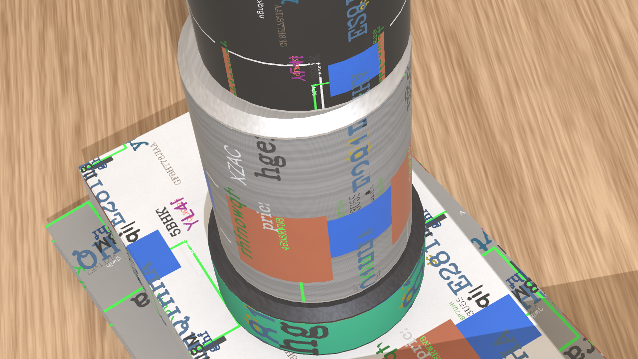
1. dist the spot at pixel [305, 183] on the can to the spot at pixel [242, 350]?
0.121 metres.
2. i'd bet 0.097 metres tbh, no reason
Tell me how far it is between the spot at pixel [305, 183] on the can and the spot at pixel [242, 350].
0.121 metres.
